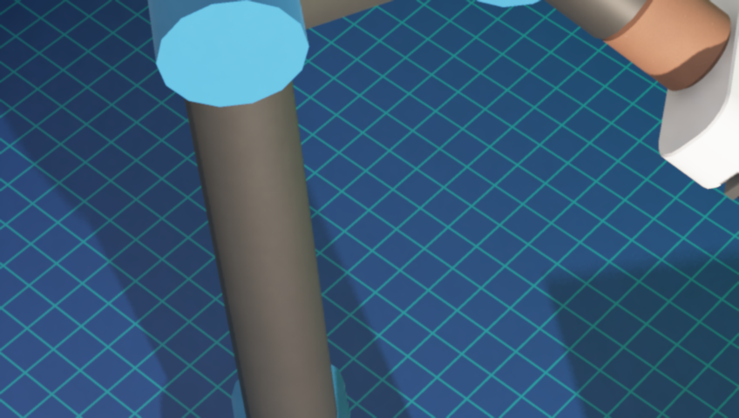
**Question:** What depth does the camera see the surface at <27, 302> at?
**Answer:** 51.8 inches.

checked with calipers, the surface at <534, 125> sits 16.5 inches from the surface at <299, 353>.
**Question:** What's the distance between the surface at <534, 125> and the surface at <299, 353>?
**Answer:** Using the given value, 16.5 inches.

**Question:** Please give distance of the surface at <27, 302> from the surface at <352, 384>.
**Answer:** 7.9 inches

